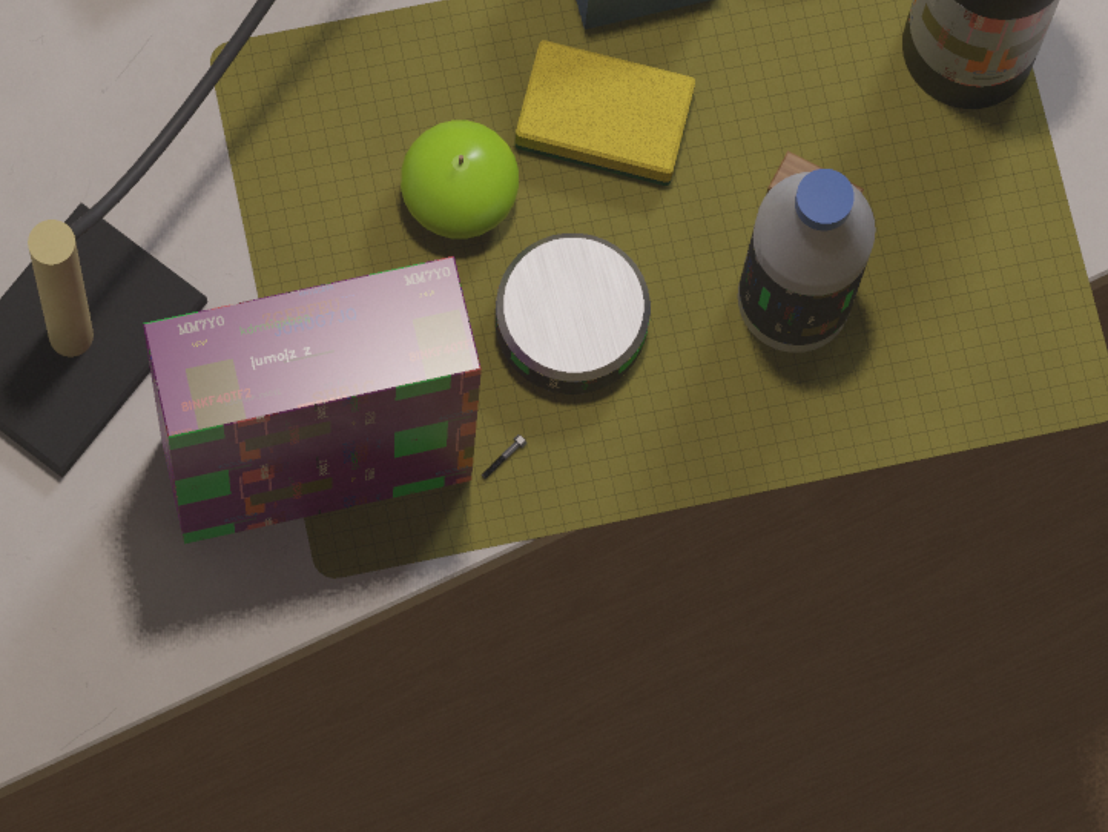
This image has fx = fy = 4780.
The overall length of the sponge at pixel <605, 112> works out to 9 cm.
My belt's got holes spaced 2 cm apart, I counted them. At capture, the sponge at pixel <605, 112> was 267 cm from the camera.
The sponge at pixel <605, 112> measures 6 cm across.
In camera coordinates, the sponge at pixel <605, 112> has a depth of 267 cm.
